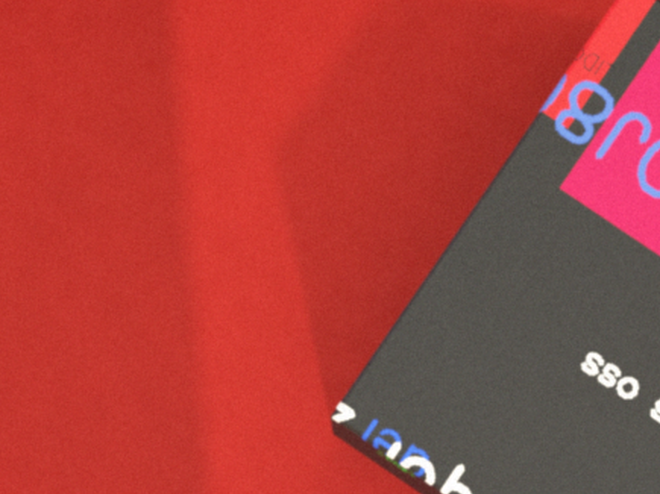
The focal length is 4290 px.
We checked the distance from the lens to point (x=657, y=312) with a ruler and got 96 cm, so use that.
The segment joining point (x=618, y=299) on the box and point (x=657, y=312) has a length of 0.9 cm.
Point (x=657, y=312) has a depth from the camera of 96 cm.
